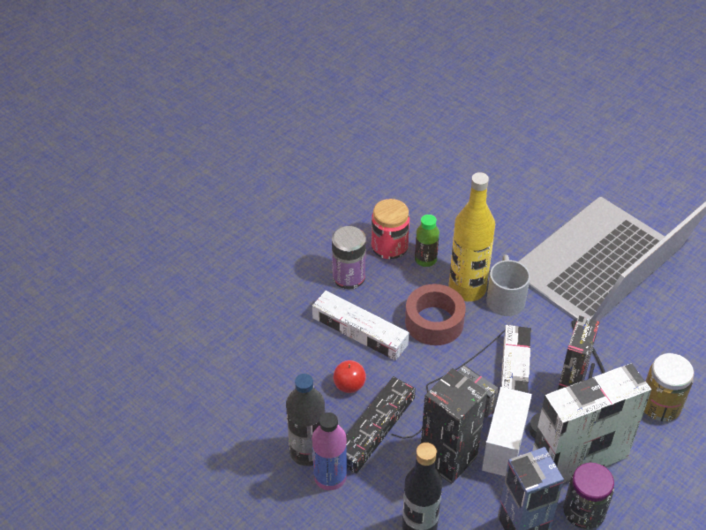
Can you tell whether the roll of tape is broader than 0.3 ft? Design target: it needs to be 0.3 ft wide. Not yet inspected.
Yes.
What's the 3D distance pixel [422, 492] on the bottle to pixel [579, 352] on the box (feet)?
1.2 ft.
